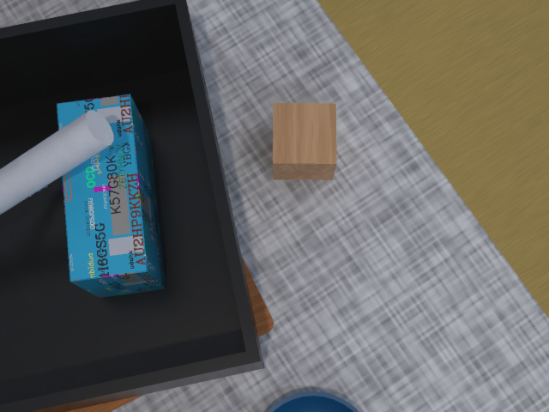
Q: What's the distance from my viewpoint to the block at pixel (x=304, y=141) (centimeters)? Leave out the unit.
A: 63.8
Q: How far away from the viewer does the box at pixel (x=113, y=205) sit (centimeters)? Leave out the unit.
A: 57.8
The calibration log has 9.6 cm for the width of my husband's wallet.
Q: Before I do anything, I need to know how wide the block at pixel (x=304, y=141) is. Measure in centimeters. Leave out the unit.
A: 4.7
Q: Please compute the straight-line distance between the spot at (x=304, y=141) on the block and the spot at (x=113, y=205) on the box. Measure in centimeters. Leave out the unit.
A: 15.4
